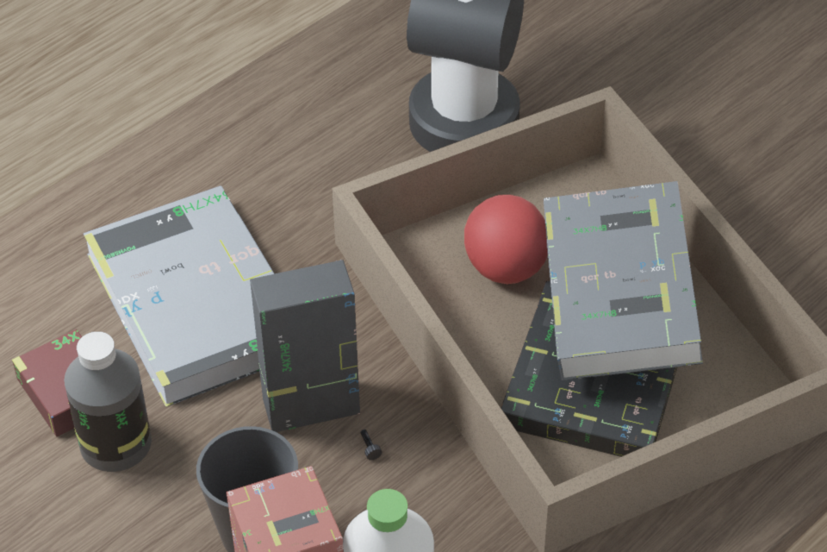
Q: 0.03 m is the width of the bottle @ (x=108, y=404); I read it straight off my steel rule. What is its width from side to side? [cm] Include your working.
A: True size = 3.0 cm, as given
No estimate is needed, so the answer is 3.0 cm.
